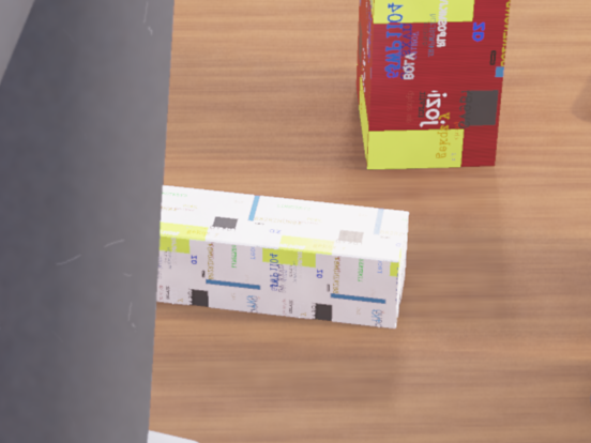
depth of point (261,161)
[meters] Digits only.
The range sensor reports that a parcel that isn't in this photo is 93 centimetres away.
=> 1.104
